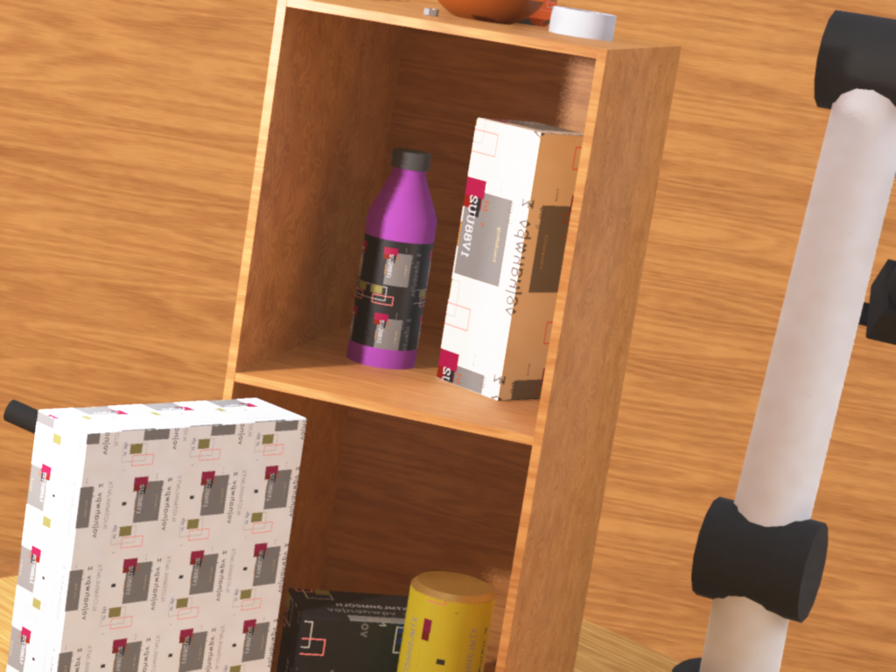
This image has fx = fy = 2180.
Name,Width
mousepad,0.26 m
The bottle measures 0.05 m across.
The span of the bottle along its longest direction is 0.17 m.
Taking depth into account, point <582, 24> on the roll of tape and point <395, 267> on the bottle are 0.23 m apart.
